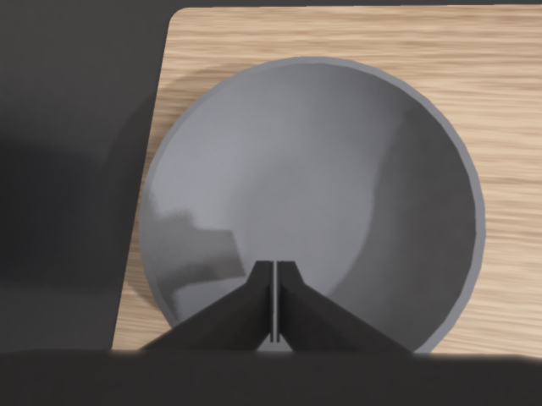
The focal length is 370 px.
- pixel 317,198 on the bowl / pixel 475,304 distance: 74 mm
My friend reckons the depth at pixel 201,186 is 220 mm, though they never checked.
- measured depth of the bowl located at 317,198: 155 mm
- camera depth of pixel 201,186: 155 mm
